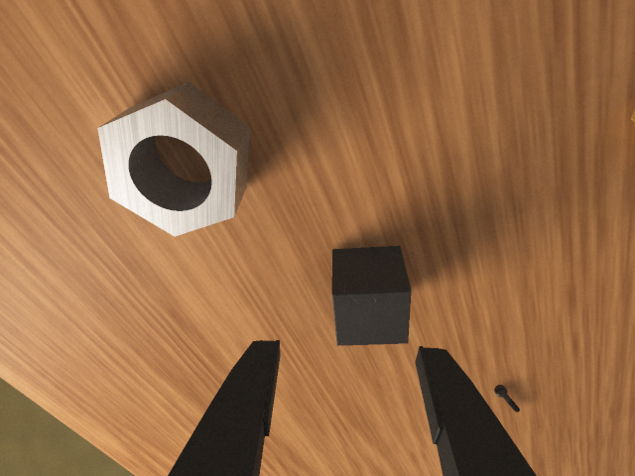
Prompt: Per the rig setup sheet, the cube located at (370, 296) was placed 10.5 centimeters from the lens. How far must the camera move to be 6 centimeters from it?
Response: It works out to 4.5 centimeters.

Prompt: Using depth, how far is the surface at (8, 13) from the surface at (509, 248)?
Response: It comes to 14.8 centimeters.

